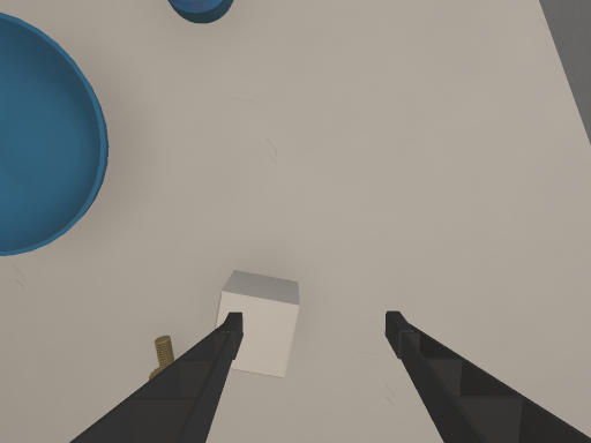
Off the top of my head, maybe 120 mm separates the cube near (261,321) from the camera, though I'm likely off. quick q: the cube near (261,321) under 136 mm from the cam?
No
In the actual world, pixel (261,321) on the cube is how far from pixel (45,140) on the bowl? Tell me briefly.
Straight line: 209 mm.
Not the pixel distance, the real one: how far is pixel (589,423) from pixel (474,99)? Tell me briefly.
About 296 mm.
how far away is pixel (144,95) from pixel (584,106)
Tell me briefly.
Straight line: 599 mm.
